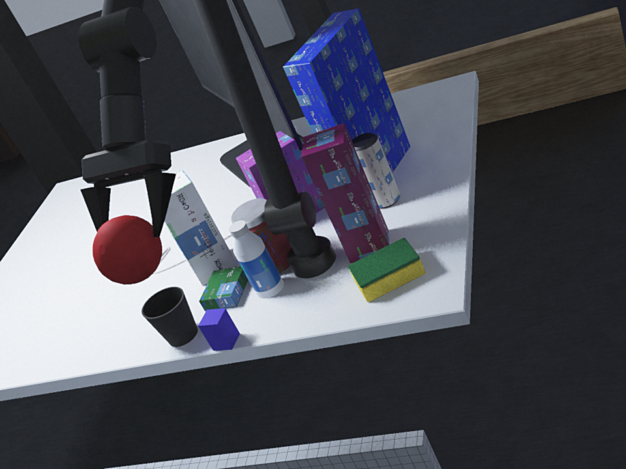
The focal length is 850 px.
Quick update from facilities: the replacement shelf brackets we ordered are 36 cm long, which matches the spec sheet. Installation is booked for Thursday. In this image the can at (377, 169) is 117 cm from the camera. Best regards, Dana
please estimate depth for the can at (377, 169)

117 cm

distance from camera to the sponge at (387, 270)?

104 cm

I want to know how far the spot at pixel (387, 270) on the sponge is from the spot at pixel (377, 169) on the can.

18 cm

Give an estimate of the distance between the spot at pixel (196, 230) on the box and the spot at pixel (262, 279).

13 cm

